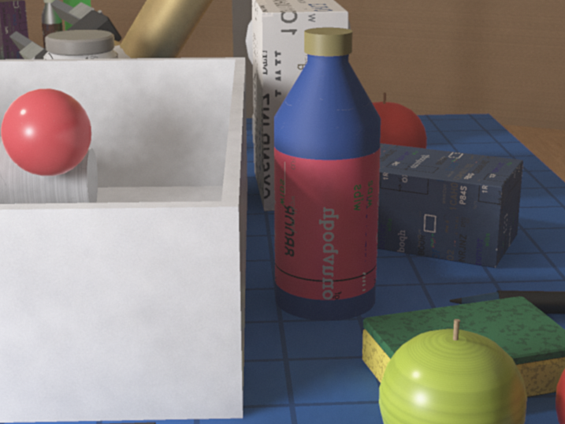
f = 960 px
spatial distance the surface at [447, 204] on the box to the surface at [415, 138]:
7 in.
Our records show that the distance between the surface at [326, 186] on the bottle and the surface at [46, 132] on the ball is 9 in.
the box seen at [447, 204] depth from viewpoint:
28 in.
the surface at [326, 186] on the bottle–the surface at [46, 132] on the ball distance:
9 in.
